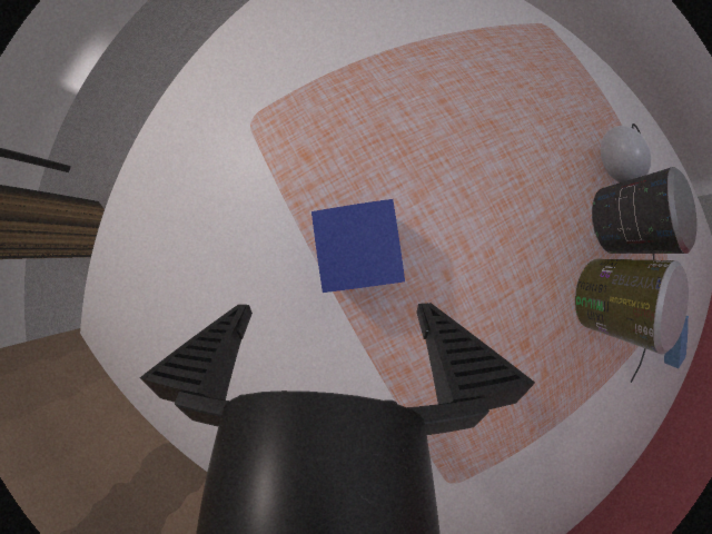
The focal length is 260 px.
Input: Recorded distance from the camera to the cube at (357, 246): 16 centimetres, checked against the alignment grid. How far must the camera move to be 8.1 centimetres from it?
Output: Going by the figure you gave, it's 7.9 centimetres.
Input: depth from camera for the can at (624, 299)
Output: The depth is 12.5 centimetres.
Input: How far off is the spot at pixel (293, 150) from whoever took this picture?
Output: The camera is 21.4 centimetres from the spot at pixel (293, 150).
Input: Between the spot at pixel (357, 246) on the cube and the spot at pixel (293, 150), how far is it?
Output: I get 12.3 centimetres.
